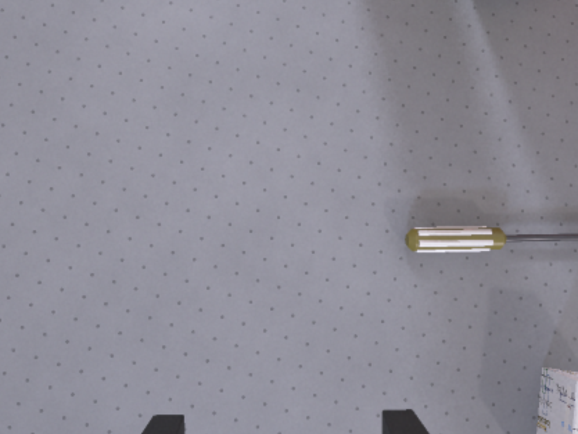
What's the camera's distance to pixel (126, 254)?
approximately 10.9 inches
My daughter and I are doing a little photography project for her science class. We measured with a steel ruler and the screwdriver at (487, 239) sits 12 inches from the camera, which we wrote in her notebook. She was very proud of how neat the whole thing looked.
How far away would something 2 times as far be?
24 inches
